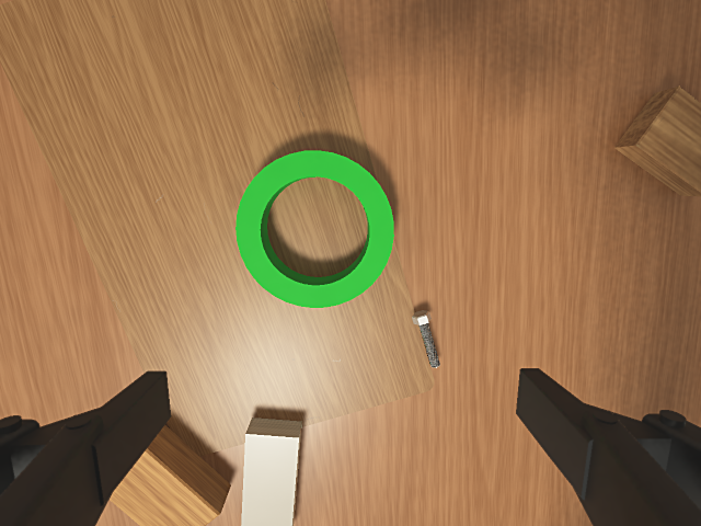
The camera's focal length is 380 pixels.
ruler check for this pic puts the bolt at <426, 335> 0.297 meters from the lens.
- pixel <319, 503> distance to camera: 0.34 meters.
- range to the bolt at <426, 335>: 0.297 meters.
